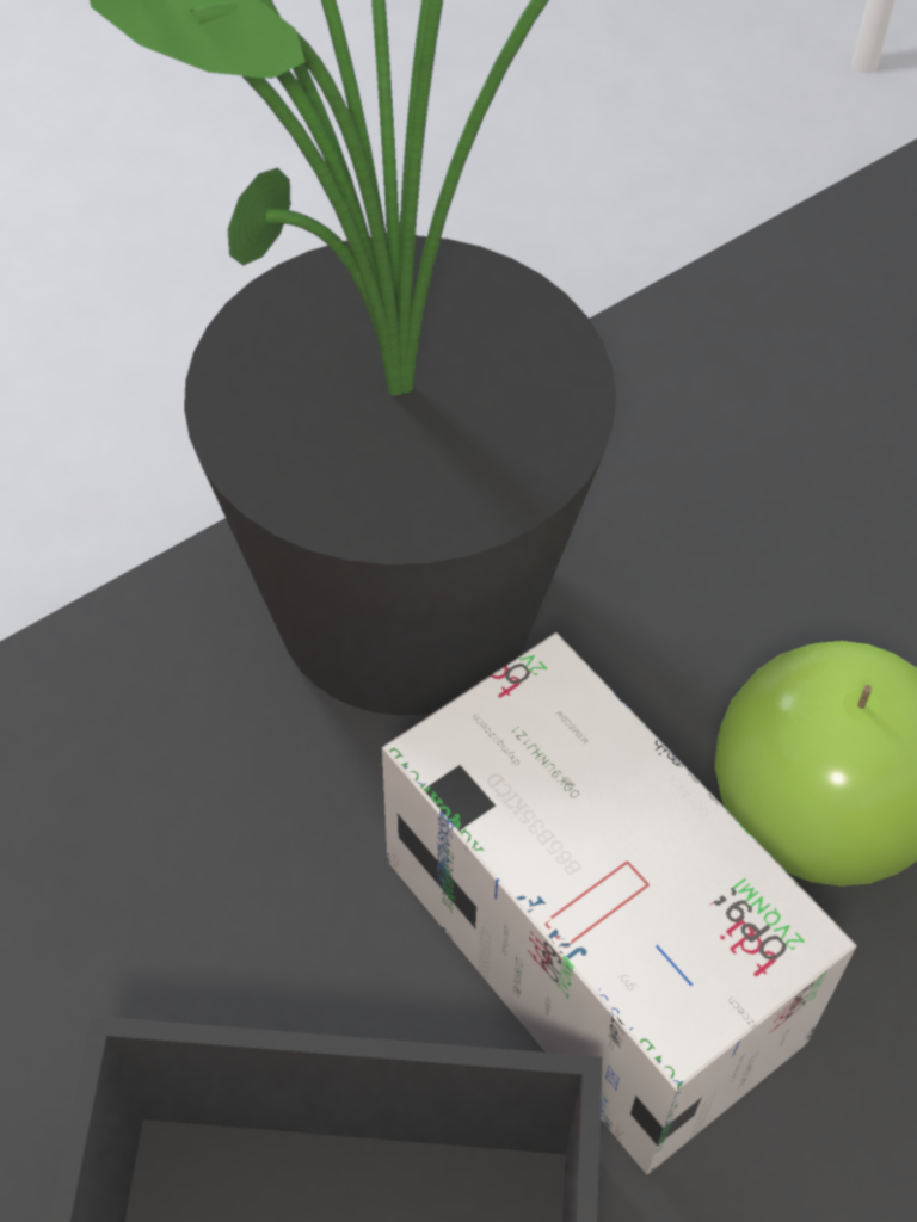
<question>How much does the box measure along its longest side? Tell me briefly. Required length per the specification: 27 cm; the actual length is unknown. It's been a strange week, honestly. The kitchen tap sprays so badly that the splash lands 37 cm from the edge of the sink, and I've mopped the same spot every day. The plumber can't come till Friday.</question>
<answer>Along its longest axis, the box measures 15 cm.</answer>
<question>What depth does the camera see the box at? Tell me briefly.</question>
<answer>In camera coordinates, the box has a depth of 50 cm.</answer>
